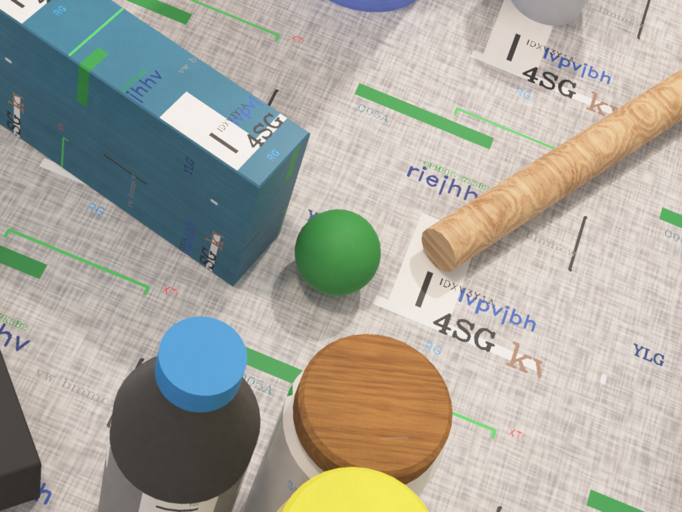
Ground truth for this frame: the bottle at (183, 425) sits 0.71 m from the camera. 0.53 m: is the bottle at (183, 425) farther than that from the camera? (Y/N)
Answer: Y
